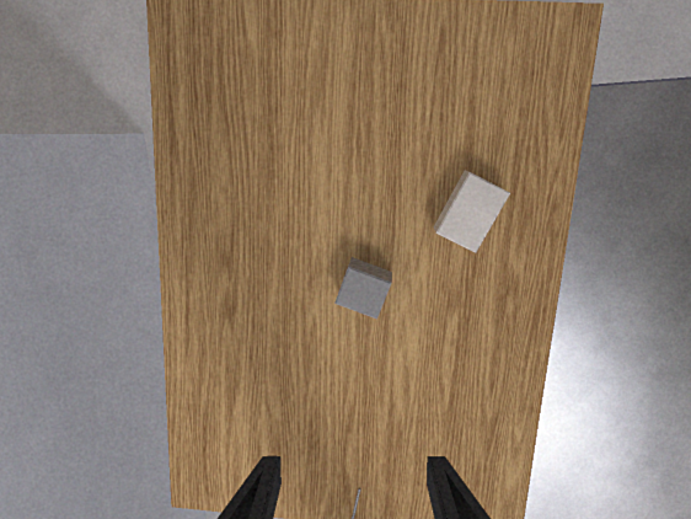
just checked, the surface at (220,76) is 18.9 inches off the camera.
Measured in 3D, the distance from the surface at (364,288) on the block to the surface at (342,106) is 7 inches.
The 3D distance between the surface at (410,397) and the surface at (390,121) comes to 11.7 inches.
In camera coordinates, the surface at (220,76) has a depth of 18.9 inches.
